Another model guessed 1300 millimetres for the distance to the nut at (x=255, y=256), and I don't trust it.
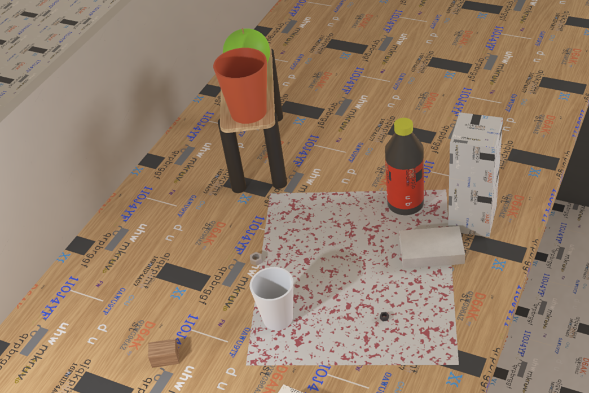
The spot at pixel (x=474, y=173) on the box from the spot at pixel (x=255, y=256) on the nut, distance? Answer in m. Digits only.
0.39
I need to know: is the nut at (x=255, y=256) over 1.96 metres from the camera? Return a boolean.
False
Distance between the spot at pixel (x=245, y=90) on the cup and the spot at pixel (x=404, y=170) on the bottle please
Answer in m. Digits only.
0.29
